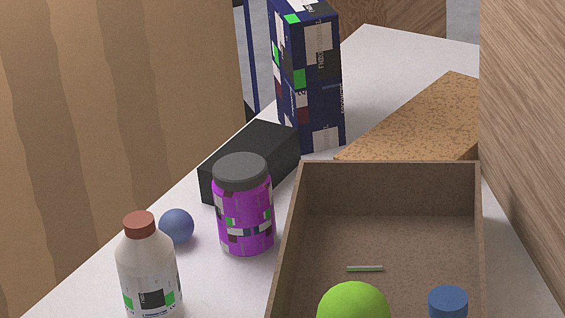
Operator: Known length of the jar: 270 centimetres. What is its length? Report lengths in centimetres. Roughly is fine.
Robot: About 11 centimetres, going by the photo. Is 270 centimetres a typo?
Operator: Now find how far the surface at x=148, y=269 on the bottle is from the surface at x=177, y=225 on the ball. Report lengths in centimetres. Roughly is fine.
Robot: 14 centimetres.
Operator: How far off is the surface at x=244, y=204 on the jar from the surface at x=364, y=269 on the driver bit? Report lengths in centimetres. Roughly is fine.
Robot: 14 centimetres.
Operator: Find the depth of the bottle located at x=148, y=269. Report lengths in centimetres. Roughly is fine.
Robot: 99 centimetres.
